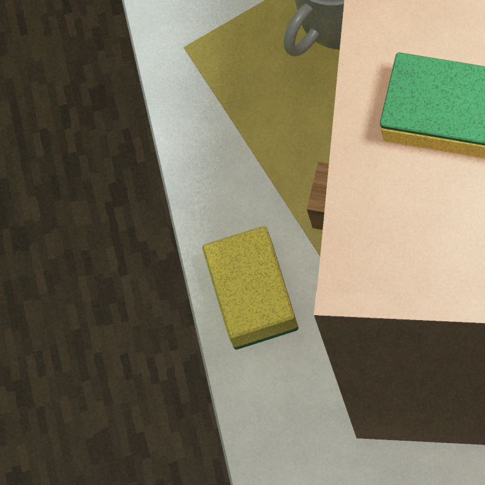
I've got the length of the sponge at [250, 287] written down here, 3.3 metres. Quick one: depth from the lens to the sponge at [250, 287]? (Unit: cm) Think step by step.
3.3 metres can't be right, so I'll go by the picture.
Actual size ≈ 9.3 cm
Edge pixels: (233, 235), (265, 339)
Size in the image = √((265 - 233)² + (339 - 235)²) = 109 px
Focal length ≈ 2160 px
Depth = focal length × actual size / size in the image = 2160 × 9.3 / 109 = 184.3 cm
